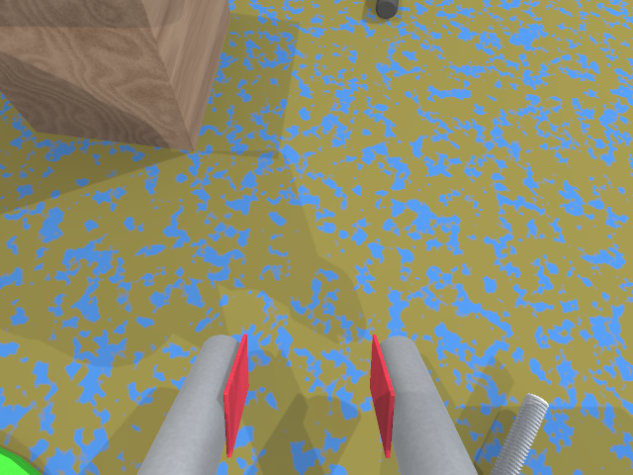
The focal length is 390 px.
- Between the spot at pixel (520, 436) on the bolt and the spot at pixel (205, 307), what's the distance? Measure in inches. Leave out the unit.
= 3.6
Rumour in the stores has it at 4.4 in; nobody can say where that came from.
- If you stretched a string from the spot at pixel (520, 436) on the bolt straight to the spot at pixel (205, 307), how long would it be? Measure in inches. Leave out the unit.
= 3.6
